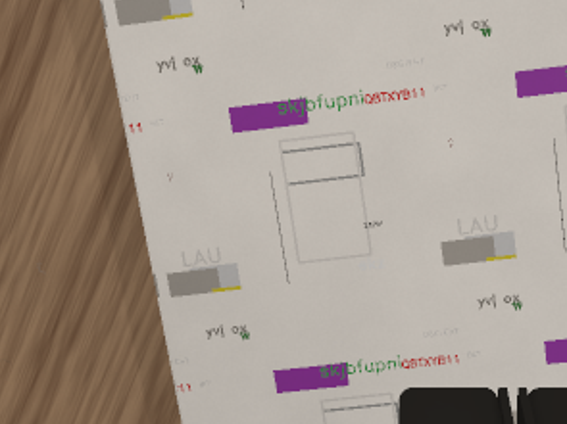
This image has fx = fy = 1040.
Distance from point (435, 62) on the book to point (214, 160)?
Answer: 6.5cm
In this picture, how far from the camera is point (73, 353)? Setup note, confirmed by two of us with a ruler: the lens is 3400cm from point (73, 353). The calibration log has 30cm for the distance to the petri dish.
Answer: I think there's been a mix-up: it looks like 33.6cm, not 3400cm.
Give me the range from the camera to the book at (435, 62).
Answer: 26.6cm
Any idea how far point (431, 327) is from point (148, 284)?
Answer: 9.1cm
